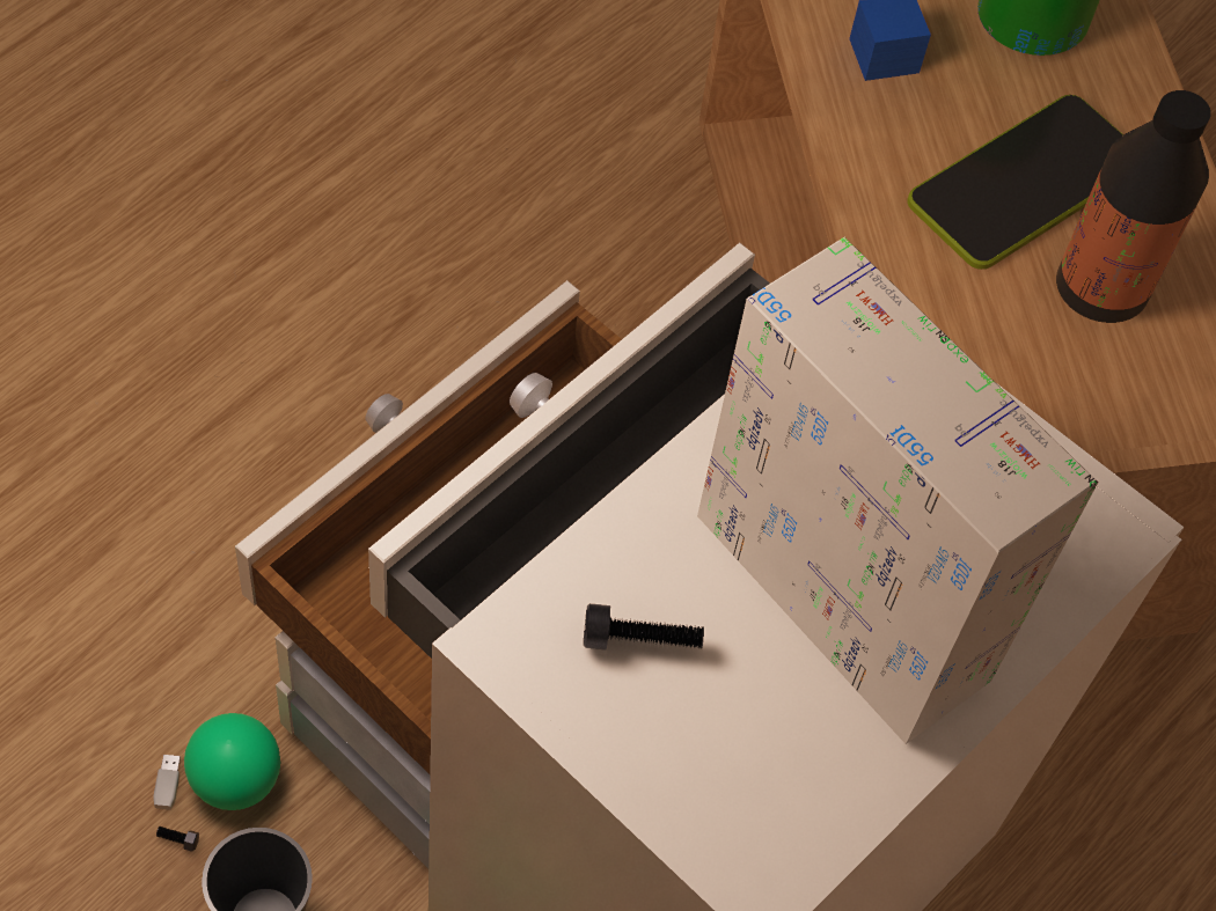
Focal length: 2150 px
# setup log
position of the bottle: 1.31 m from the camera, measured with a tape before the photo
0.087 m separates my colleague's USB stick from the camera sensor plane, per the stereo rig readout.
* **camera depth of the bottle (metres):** 1.31
